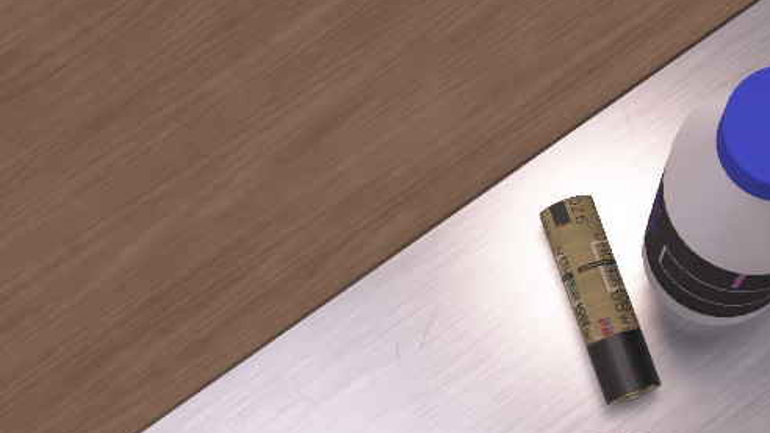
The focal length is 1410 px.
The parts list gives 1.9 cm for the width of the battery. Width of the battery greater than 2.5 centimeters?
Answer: no
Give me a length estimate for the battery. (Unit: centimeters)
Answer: roughly 7.4 centimeters
